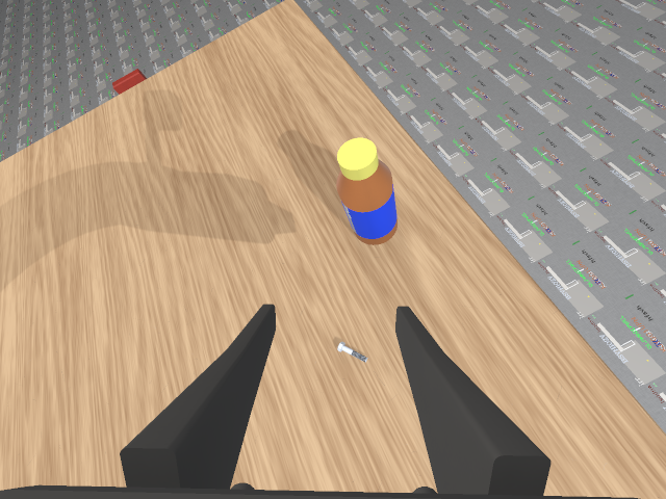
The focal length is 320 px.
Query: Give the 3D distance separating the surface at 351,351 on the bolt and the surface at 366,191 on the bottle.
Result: My estimate is 144 mm.
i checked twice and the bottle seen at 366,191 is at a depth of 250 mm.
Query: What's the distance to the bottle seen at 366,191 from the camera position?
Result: 250 mm, as you mentioned.
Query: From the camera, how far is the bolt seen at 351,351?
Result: Depth: 286 mm.
